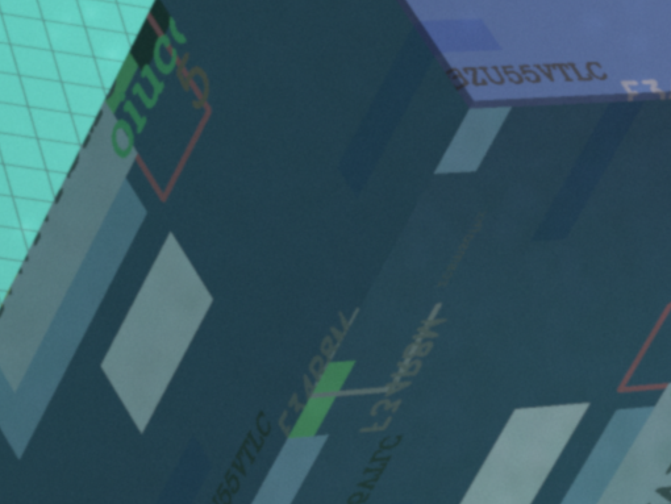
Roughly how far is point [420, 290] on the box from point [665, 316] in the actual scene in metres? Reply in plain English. Going straight from point [420, 290] on the box to point [665, 316] covers 0.052 m.
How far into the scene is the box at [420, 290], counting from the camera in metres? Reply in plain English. The depth of the box at [420, 290] is 0.891 m.
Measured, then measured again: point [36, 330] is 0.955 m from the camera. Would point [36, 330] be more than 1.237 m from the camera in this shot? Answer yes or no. No
